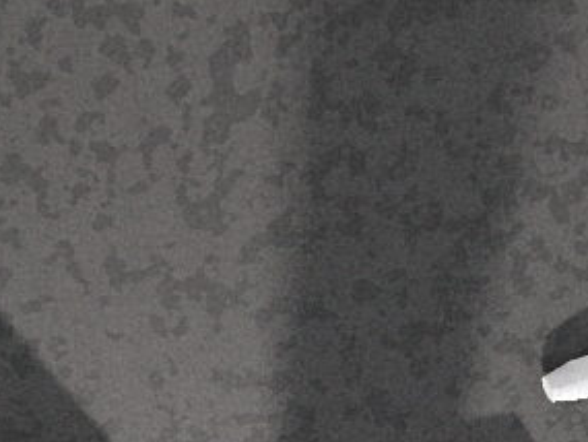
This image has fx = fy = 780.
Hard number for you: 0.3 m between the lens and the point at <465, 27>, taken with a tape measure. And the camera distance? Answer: 0.3 m
